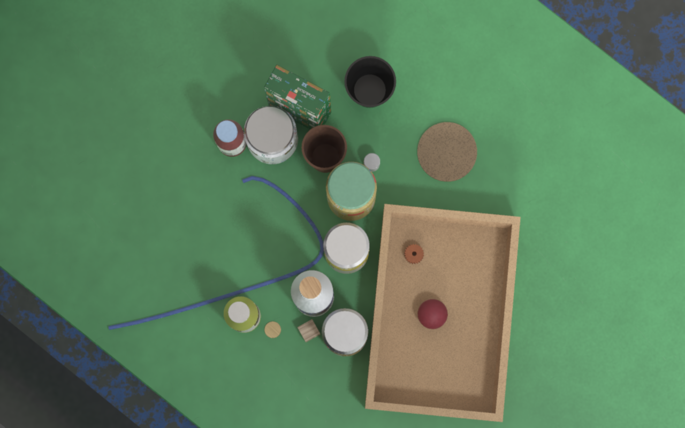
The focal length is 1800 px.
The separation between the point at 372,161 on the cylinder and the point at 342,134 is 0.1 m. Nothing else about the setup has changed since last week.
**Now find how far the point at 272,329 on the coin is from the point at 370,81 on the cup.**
0.41 m

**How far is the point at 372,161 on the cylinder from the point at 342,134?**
0.1 m

